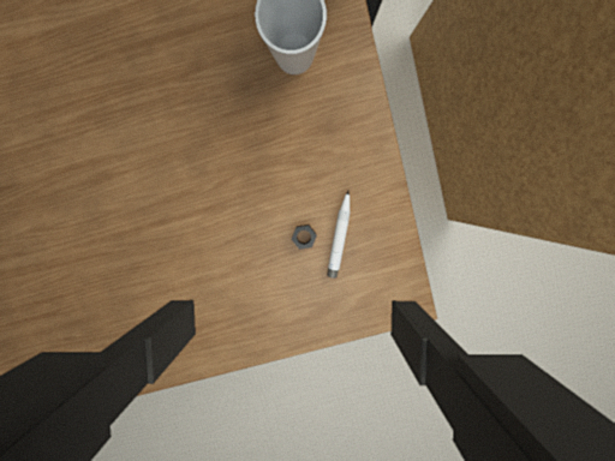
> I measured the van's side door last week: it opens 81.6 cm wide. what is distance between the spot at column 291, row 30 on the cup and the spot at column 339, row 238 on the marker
28.1 cm
